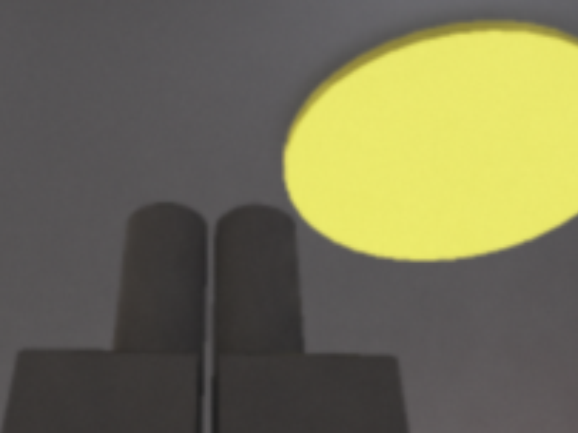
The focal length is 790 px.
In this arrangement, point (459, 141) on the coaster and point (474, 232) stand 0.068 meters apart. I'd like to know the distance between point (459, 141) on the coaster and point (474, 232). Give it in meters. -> It comes to 0.068 meters.
